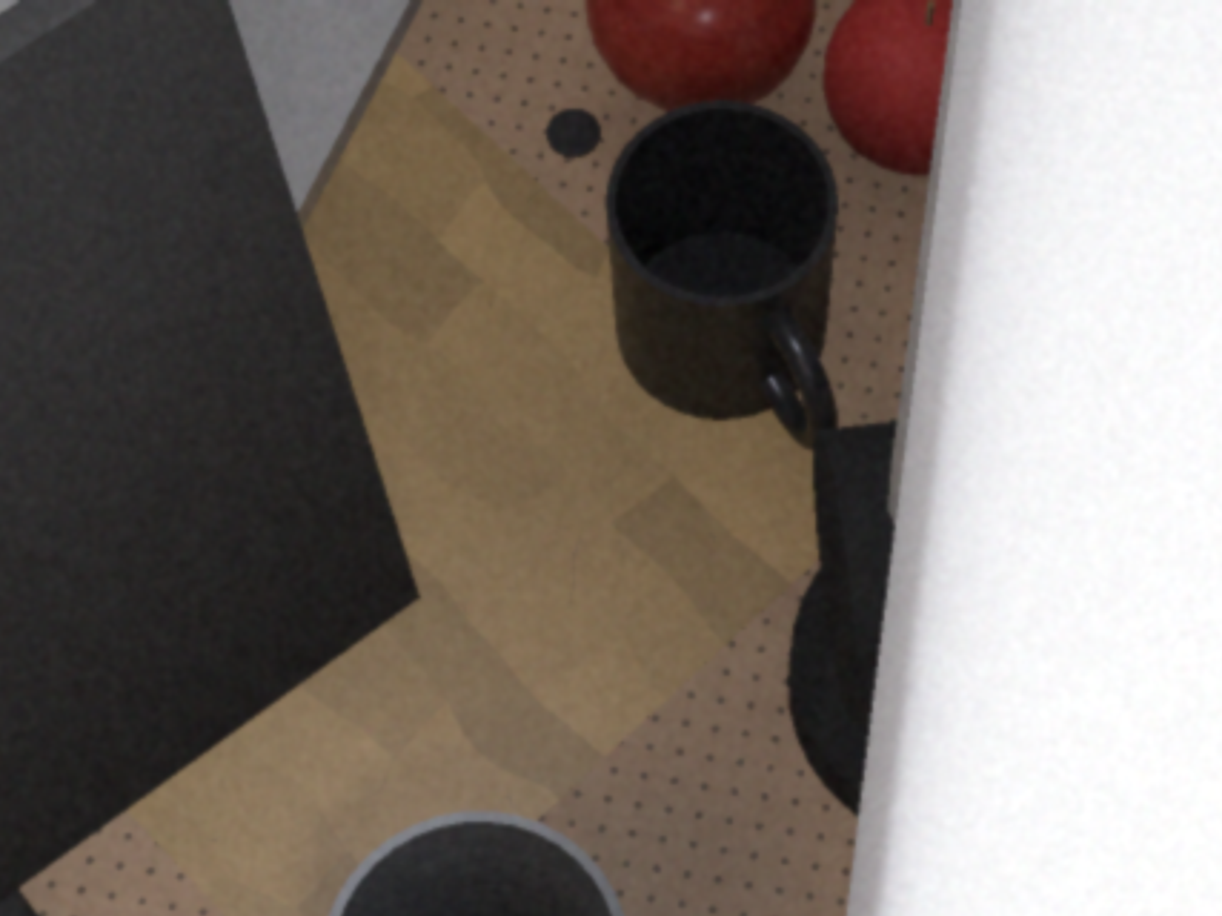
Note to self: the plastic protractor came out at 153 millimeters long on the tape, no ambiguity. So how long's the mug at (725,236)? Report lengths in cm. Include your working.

Distance from the camera ≈ 79.0 cm
Opposite edges: (722, 101), (722, 419)
Span in the image = 419 - 101 = 318 px
Focal length ≈ 2420 px
Physical span = distance from the camera × span in the image / focal length = 79.0 × 318 / 2420 = 10.4 cm
